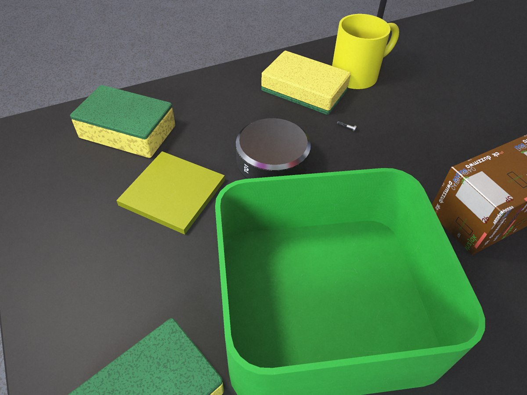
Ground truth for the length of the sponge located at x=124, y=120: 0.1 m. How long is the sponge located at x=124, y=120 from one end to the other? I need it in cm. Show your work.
Physical size = 10.0 cm (your figure)
So the length is 10.0 cm.
